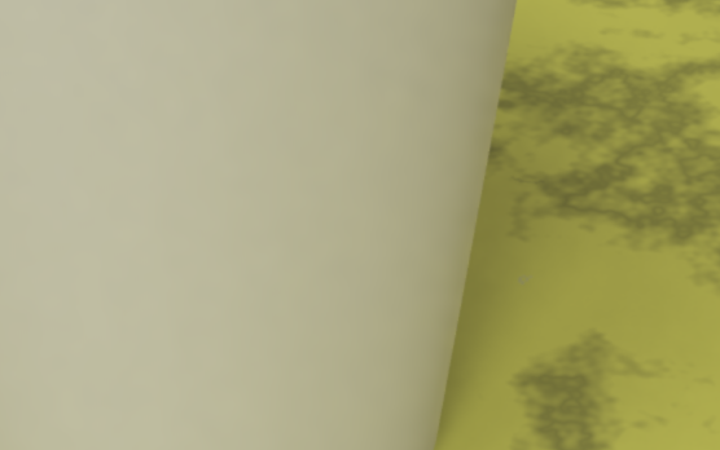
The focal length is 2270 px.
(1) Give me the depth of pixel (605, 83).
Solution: About 35.4cm from the camera.
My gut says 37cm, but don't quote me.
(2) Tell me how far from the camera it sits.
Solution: 35.4cm from the camera.
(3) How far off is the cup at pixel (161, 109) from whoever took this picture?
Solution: Roughly 21.2cm.
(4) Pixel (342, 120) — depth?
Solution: It's about 22cm away.
